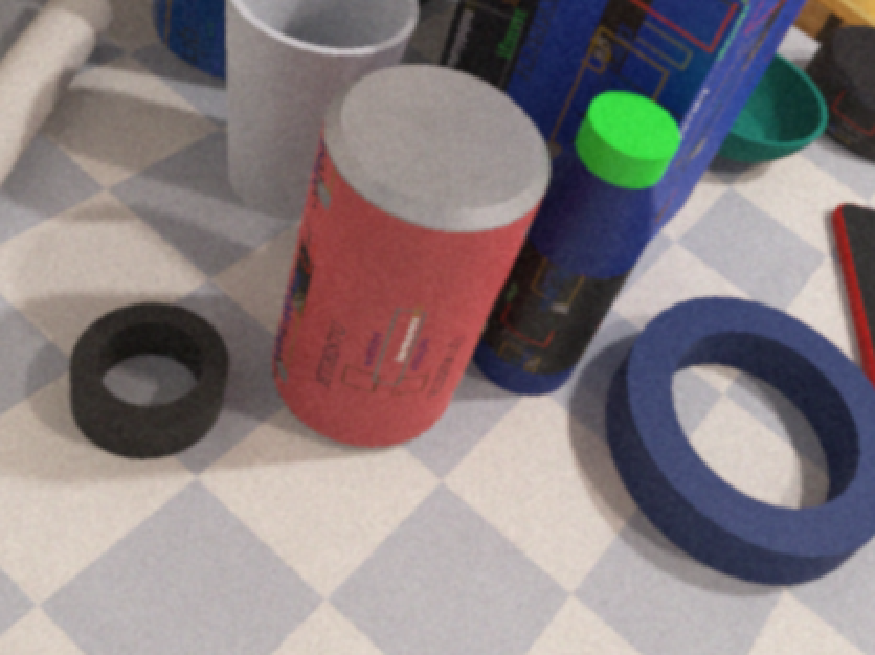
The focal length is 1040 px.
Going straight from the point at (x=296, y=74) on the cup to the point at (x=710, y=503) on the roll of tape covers 0.203 m.
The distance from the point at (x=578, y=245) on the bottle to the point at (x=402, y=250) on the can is 0.073 m.
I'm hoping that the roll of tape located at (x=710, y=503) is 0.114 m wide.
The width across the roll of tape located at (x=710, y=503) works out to 0.107 m.
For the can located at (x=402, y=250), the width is 0.062 m.
